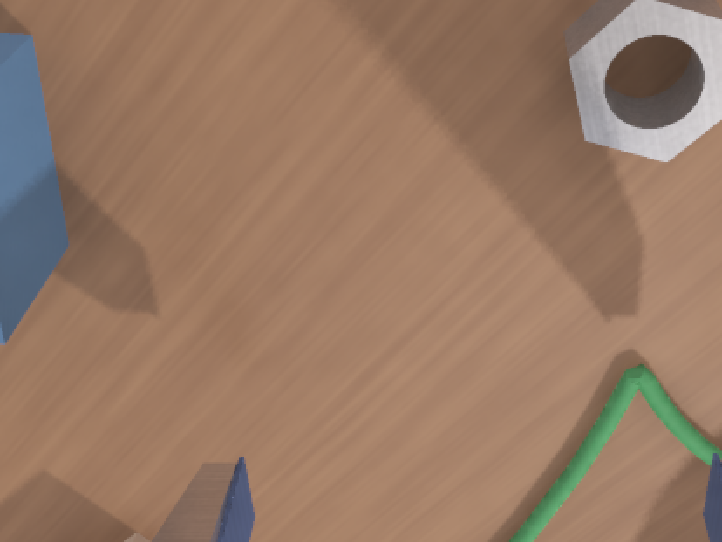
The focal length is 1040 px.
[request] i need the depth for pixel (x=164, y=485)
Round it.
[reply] 19cm
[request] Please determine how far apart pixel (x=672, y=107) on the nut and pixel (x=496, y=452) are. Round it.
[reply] 7cm
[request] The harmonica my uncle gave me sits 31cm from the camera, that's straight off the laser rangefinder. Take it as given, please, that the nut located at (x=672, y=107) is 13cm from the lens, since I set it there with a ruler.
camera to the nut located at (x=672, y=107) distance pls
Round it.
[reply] 13cm
